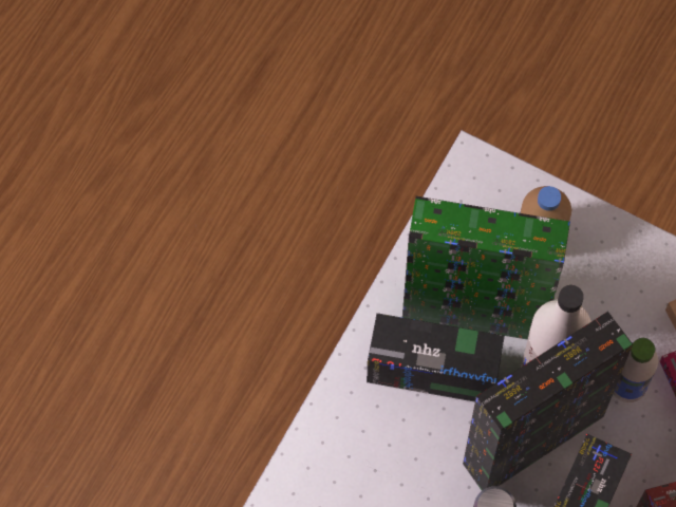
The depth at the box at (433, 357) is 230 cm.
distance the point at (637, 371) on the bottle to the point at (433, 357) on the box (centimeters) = 22
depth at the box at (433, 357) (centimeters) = 230
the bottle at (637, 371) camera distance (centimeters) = 227
